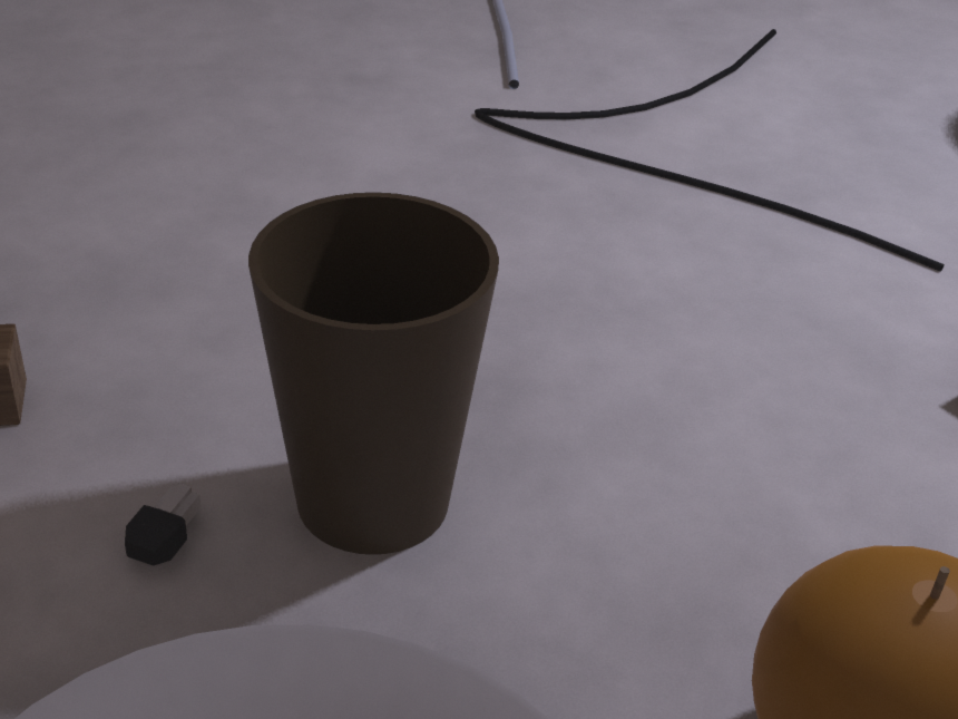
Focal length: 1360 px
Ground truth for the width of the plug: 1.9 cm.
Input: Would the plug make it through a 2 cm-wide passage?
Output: Yes
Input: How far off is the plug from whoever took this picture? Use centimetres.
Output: Roughly 46.2 cm
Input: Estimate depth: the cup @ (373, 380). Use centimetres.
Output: Roughly 40.7 cm
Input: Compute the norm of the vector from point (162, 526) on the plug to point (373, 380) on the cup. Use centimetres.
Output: Roughly 10.2 cm
